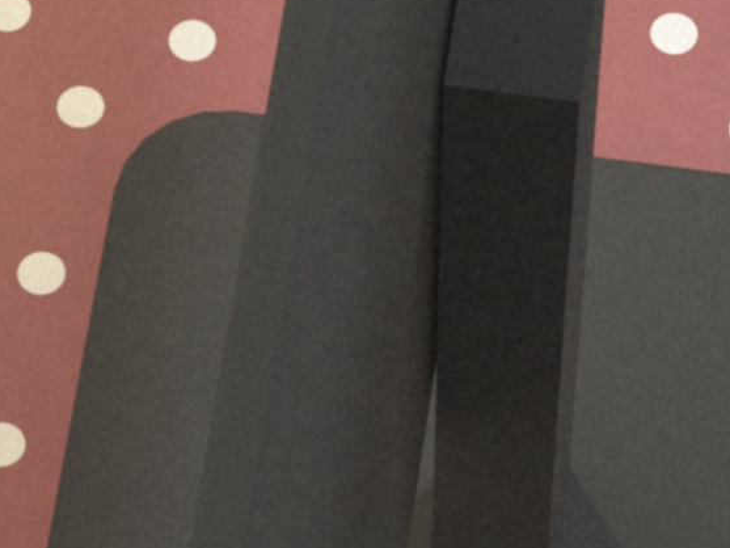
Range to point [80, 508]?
Roughly 50.5 in from the viewpoint.

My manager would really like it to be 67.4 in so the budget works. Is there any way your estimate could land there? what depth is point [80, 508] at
Close to 50.5 in.

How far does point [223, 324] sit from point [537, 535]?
Roughly 5.5 in.

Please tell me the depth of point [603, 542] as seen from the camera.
It's roughly 50.4 in from the lens.

